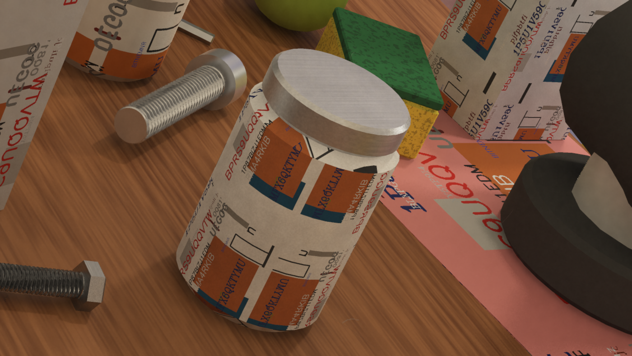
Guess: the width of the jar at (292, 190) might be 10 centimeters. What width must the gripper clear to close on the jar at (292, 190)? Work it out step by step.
Depth ~ 80.7 cm
Edges: (220, 156), (364, 228)
Size in pixels = sqrt((364 - 220)**2 + (228 - 156)**2) = 161 px
Focal length ~ 1820 px
Physical size = depth * size in pixels / focal length = 80.7 * 161 / 1820 = 7.1 cm
